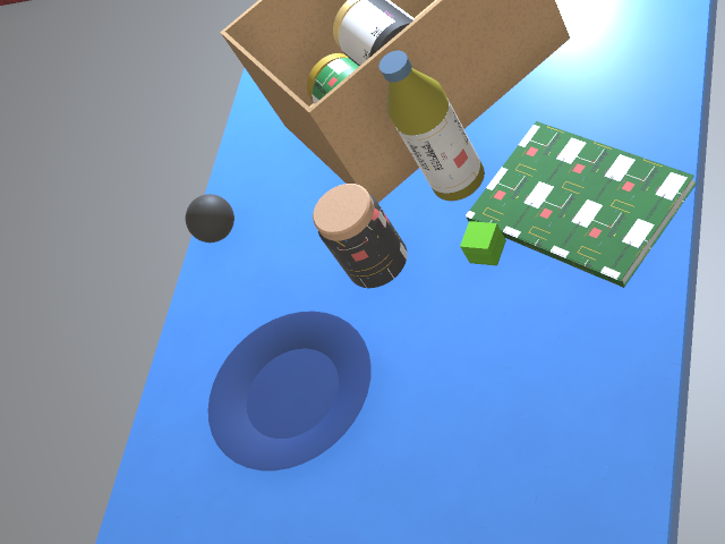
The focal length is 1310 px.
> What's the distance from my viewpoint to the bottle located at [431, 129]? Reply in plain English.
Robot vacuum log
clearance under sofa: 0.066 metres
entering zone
Somewhere near 1.34 metres.
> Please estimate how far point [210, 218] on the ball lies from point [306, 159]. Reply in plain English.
Close to 0.14 metres.
